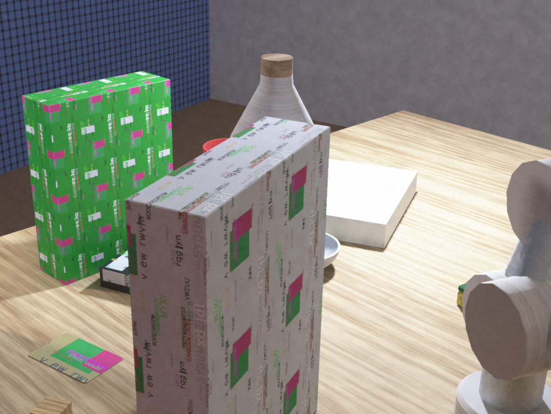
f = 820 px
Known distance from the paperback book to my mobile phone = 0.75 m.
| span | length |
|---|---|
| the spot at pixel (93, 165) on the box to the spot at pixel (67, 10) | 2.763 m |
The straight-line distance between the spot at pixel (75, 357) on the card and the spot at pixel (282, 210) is 0.312 m.
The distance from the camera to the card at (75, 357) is 0.744 m.
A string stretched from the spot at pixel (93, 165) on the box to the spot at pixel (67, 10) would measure 2.763 m.
